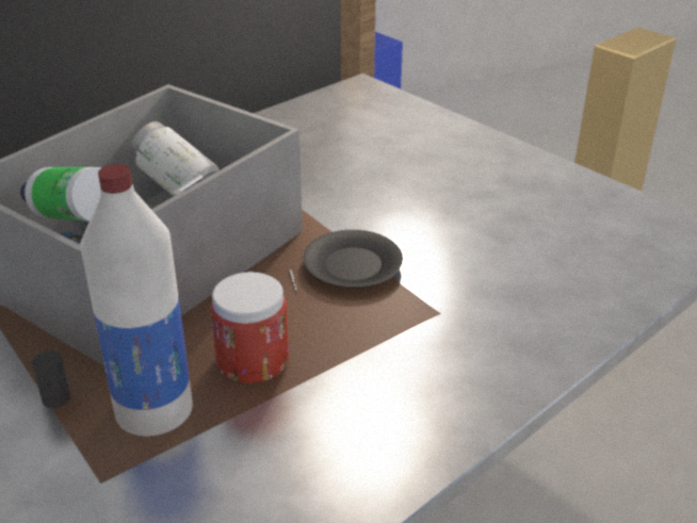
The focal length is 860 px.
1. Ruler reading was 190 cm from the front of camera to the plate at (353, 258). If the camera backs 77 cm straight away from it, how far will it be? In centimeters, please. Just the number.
267
